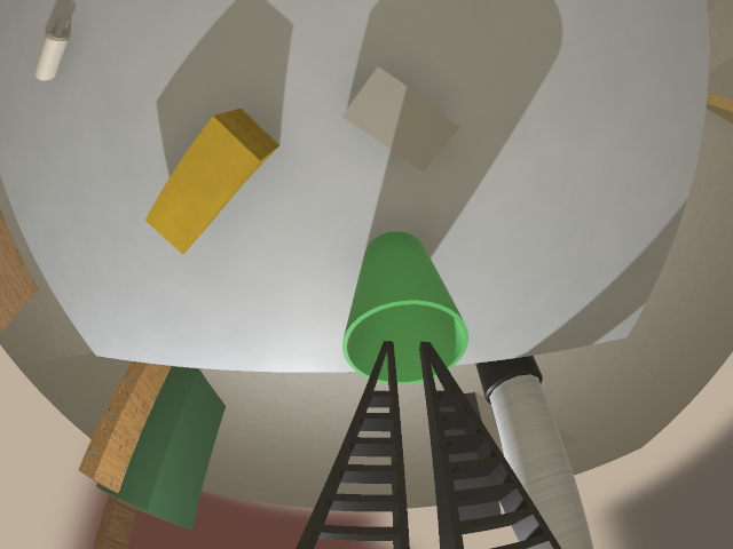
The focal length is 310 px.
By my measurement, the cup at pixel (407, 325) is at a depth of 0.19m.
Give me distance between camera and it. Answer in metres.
0.19m
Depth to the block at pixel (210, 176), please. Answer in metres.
0.138m
